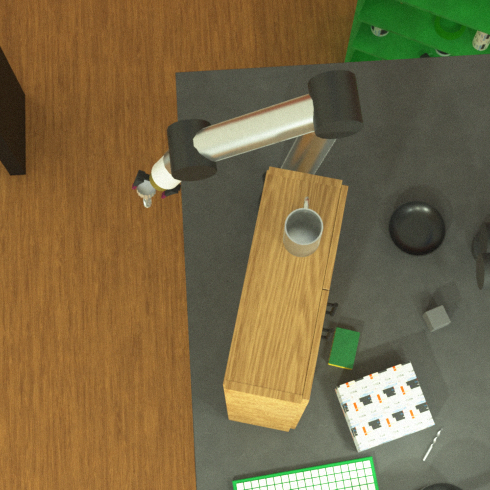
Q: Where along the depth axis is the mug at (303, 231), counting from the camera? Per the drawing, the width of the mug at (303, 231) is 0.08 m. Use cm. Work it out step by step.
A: Physical size ≈ 8.0 cm (your figure)
Edge pixels: (285, 223), (322, 230)
Size in the image = √((322 − 285)² + (230 − 223)²) = 38 px
Focal length ≈ 1030 px
Distance = focal length × physical size ÷ size in the image = 1030 × 8.0 ÷ 38 = 216.8 cm
